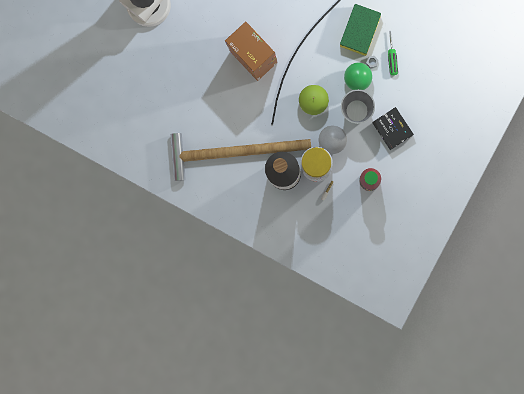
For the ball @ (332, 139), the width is 0.06 m.
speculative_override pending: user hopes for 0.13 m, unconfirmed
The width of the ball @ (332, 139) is 0.06 m.
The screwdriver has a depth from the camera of 3.1 m.
